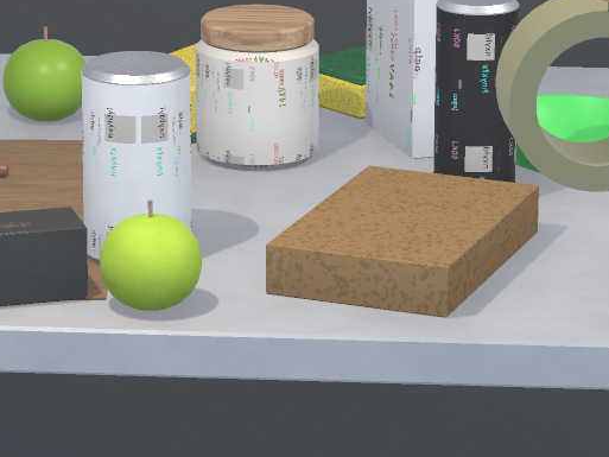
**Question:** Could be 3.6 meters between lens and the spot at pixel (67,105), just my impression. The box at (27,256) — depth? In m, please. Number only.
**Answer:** 1.98

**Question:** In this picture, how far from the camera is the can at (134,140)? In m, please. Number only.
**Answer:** 2.03

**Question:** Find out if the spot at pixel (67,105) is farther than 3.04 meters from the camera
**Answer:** no

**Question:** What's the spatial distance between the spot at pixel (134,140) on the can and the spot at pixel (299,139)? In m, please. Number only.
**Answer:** 0.25

